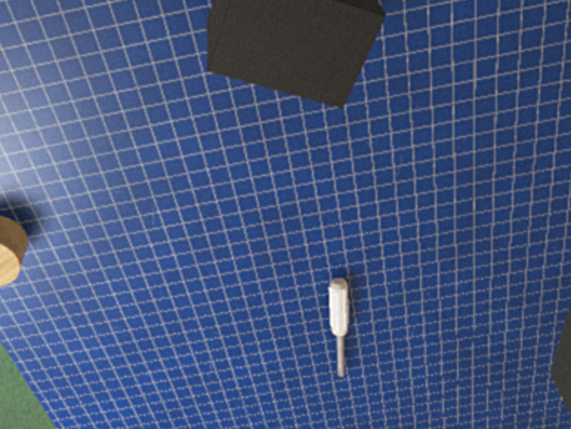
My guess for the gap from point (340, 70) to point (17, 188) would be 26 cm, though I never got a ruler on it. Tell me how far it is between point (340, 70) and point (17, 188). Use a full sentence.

The distance from point (340, 70) to point (17, 188) is 27.3 cm.

